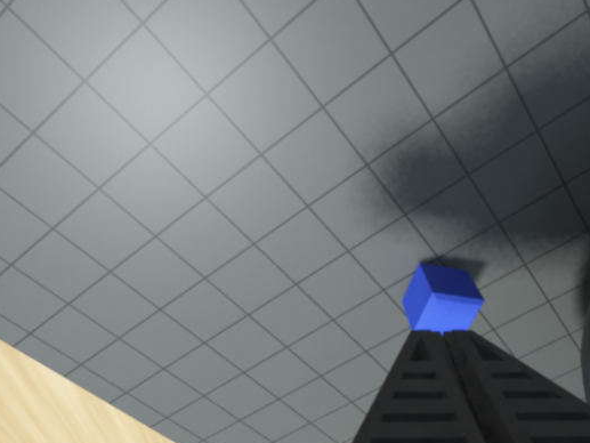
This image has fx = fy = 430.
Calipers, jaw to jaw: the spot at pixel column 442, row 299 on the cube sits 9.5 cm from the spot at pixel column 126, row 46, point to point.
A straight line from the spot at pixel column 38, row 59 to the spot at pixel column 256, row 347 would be 9.8 cm long.
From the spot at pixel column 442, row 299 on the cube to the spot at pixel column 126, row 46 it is 9.5 cm.
